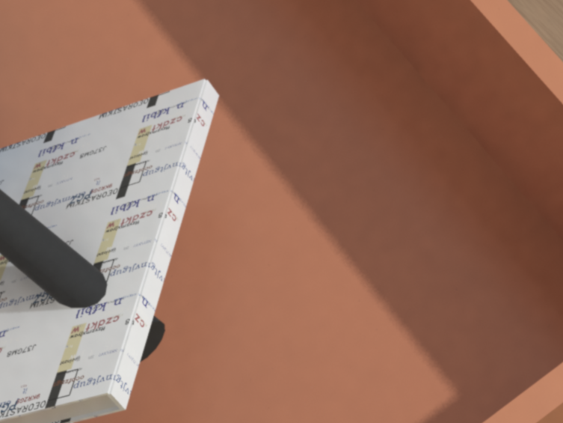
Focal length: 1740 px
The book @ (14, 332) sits 75 centimetres from the camera.
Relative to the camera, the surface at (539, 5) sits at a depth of 92 centimetres.
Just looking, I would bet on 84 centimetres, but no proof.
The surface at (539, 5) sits 92 centimetres from the camera.
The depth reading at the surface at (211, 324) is 85 centimetres.
